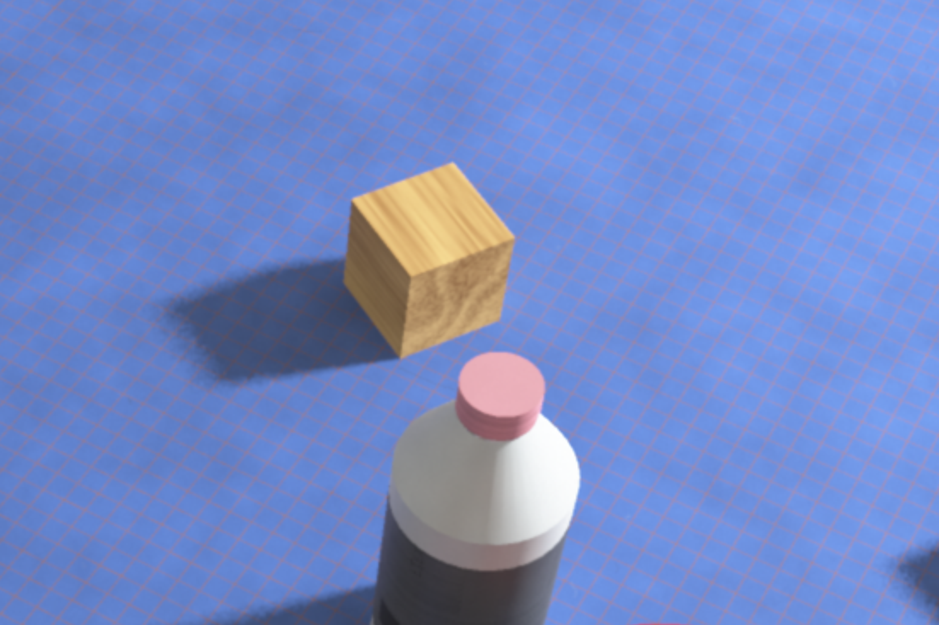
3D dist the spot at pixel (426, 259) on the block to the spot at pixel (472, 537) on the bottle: 20.4 centimeters.
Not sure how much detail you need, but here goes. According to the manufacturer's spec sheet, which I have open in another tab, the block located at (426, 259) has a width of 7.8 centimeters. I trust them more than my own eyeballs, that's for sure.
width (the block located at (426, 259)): 7.8 centimeters.
